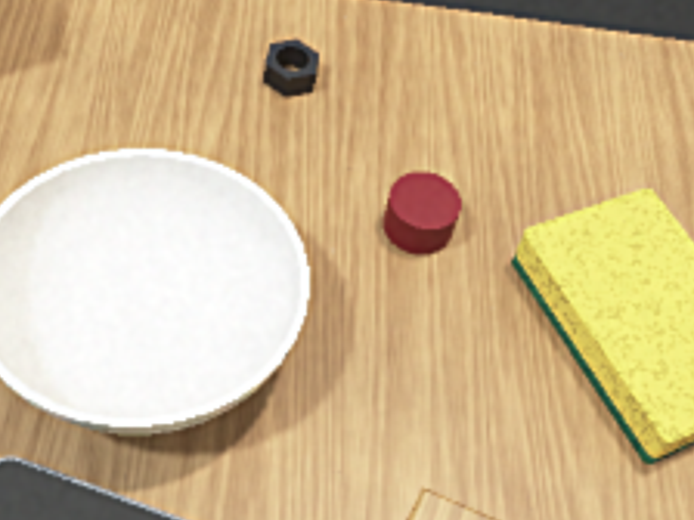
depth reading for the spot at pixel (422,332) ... 416 mm.
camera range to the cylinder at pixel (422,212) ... 429 mm.
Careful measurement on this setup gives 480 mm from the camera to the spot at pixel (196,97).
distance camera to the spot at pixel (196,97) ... 480 mm.
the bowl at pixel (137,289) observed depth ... 406 mm.
